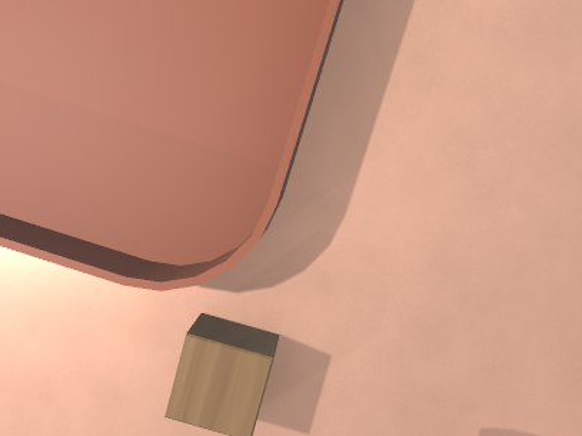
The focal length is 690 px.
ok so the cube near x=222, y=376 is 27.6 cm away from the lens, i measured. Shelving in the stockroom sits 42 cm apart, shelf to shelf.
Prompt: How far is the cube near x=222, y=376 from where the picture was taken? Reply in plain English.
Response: The depth is 27.6 cm.

